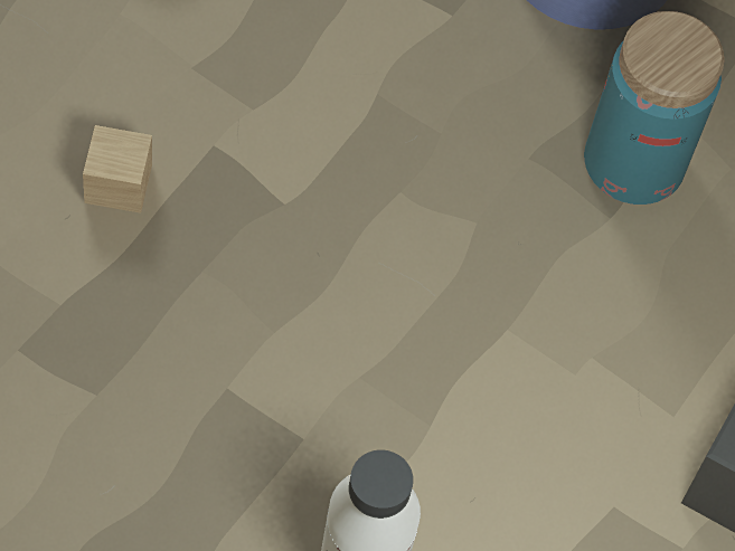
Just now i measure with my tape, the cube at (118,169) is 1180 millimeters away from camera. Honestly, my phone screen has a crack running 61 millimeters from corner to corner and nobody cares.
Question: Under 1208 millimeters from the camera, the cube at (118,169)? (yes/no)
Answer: yes

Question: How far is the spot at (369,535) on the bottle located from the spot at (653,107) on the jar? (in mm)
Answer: approximately 274 millimeters

